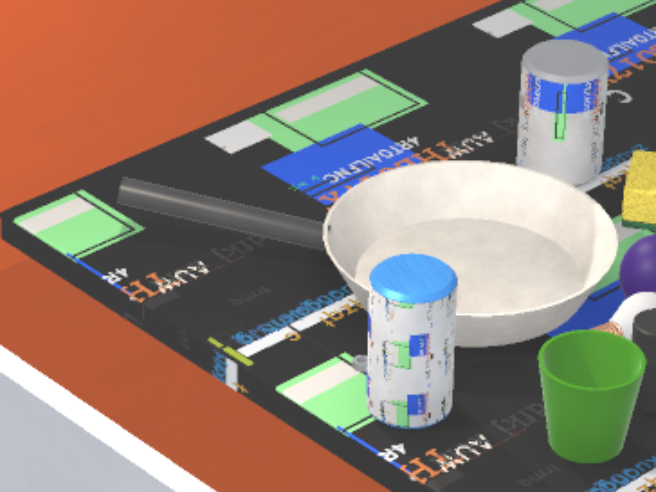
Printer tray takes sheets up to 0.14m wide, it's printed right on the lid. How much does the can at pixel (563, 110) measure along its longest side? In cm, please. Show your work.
Depth ≈ 270.2 cm
Edge pixels: (557, 177), (566, 41)
Size in the image = √((566 - 557)² + (177 - 41)²) = 136 px
Focal length ≈ 3150 px
True size = depth · size in the image / focal length = 270.2 · 136 / 3150 = 11.7 cm
